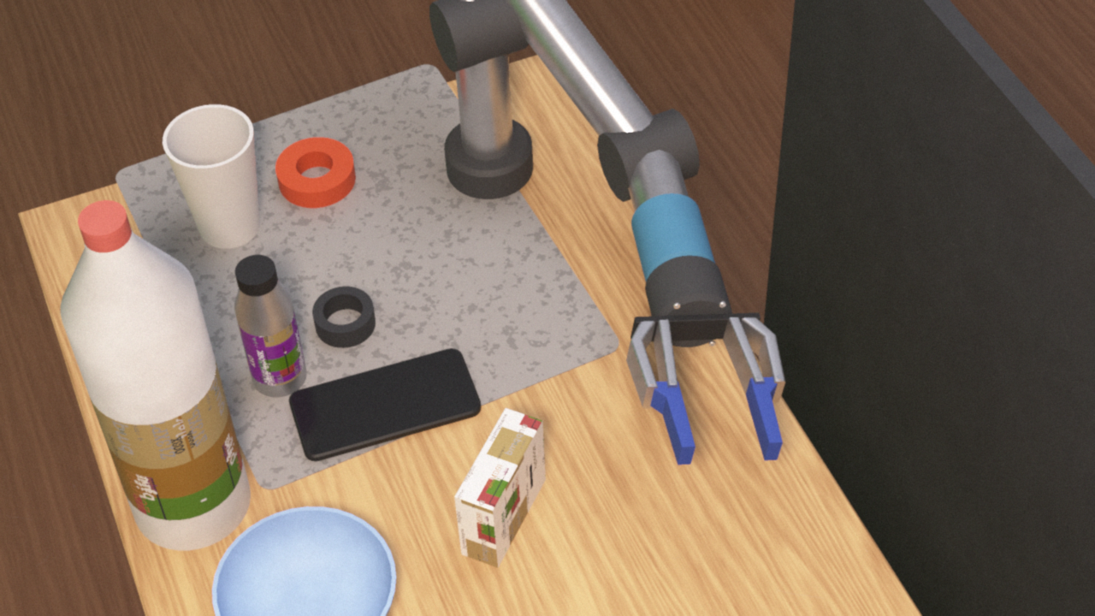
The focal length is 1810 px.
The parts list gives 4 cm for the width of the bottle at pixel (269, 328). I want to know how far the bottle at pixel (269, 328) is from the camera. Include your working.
Real size = 4.0 cm (given)
Opposite edges: (241, 332), (295, 318)
Apparent size = sqrt((295 - 241)^2 + (332 - 318)^2) = 56 px
Distance from the camera = focal length * real size / apparent size = 1810 * 4.0 / 56 = 129.3 cm
